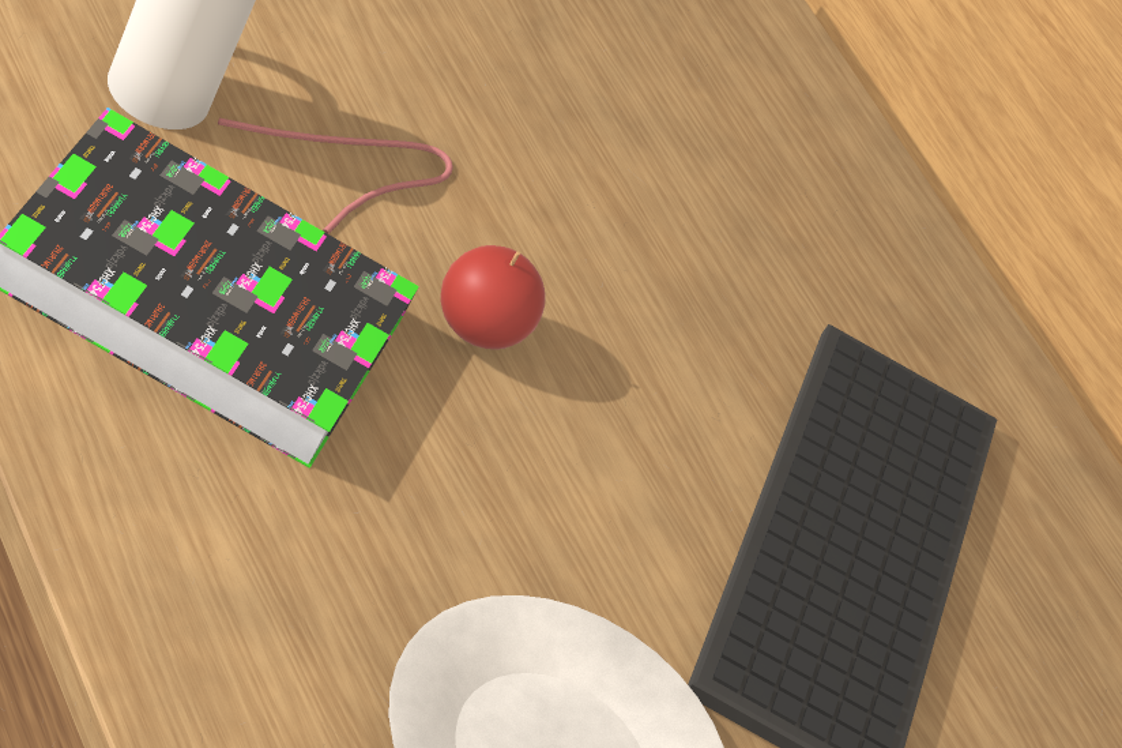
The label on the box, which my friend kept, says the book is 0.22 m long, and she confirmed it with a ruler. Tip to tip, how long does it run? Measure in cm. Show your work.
Real span = 22.0 cm, as given
So the length is 22.0 cm.
